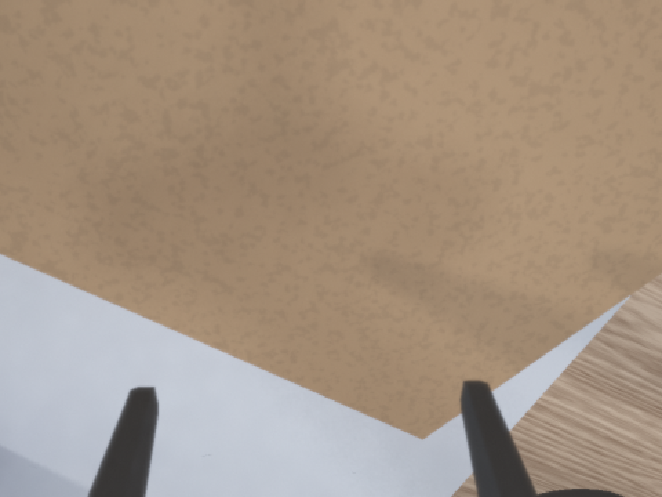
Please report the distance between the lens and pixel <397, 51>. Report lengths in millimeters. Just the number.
163
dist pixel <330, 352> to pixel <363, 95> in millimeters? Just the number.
95
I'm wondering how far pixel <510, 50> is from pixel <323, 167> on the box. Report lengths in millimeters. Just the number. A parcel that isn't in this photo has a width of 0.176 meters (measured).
54
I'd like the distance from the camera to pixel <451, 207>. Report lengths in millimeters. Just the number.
194
